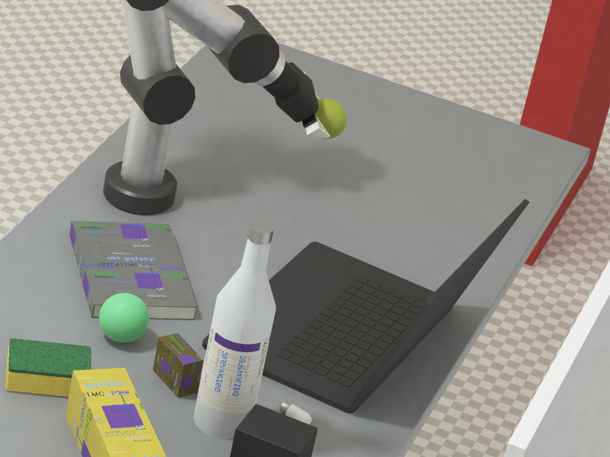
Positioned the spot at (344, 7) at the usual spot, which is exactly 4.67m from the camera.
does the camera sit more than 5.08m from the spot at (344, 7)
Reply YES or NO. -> NO
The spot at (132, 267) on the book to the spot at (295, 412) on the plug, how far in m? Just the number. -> 0.29
